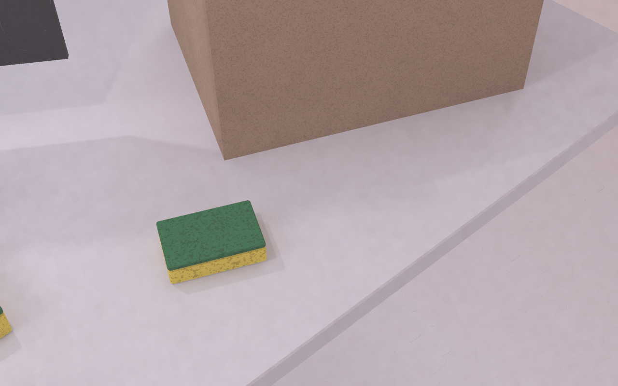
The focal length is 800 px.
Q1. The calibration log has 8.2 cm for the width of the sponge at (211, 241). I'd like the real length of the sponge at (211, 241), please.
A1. 11.9 cm

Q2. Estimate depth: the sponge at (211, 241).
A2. 96.5 cm

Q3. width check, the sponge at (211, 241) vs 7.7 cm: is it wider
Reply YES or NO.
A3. YES

